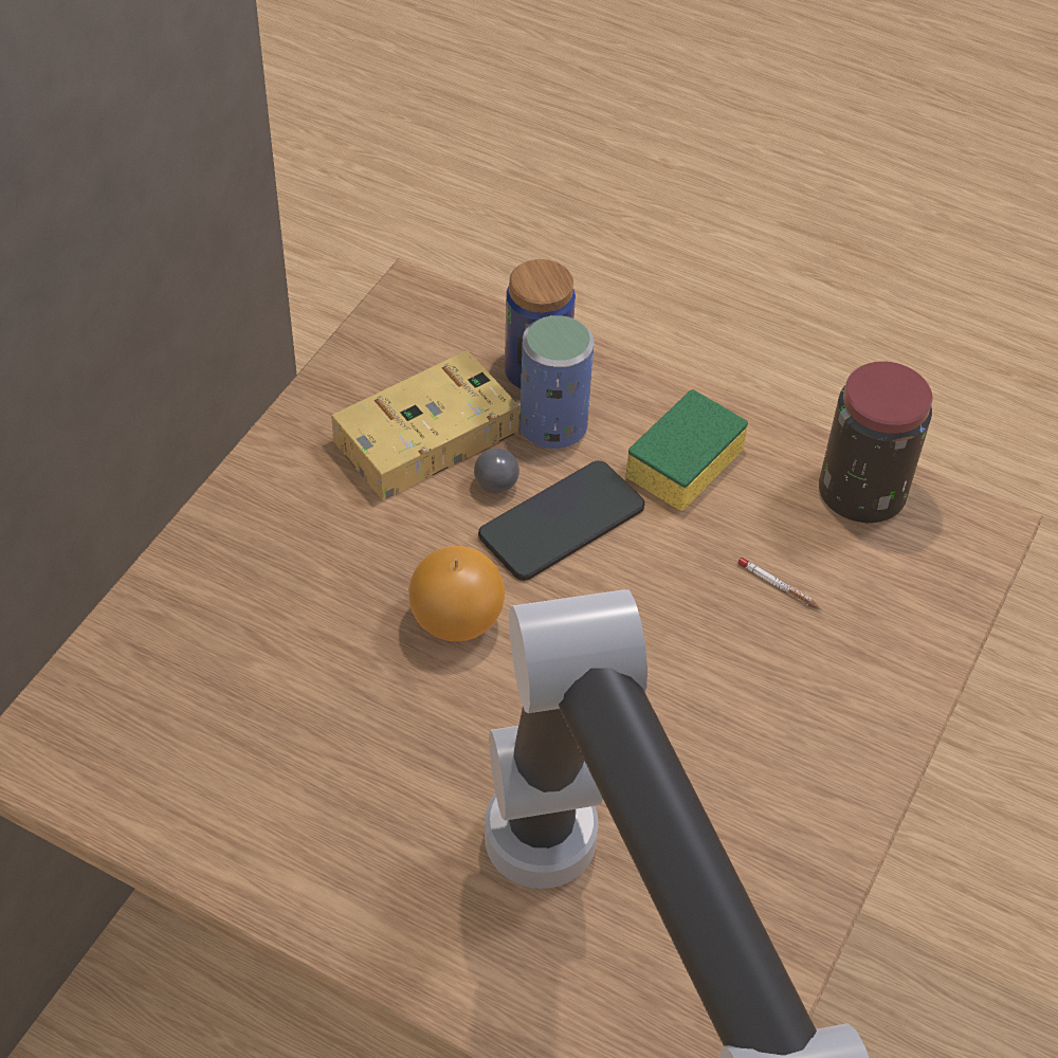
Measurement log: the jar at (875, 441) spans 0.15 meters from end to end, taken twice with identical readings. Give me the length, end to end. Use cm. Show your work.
Actual span ≈ 15.0 cm, as given
So the length is 15.0 cm.
